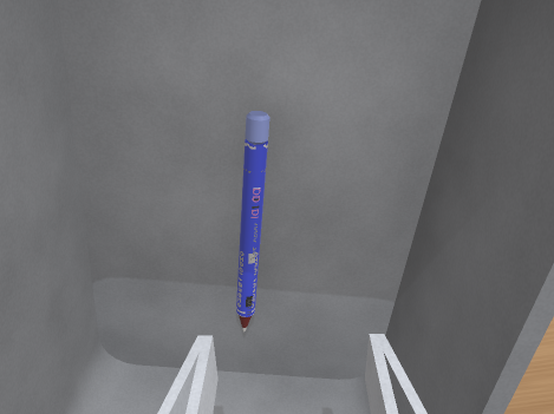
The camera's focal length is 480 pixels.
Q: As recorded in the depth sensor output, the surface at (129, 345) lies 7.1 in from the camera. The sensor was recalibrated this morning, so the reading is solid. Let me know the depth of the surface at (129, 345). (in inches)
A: 7.1 in
